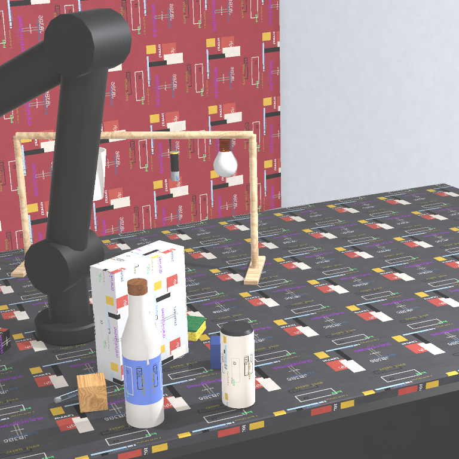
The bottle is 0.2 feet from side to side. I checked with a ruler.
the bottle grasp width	0.2 feet
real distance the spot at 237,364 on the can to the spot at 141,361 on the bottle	0.5 feet
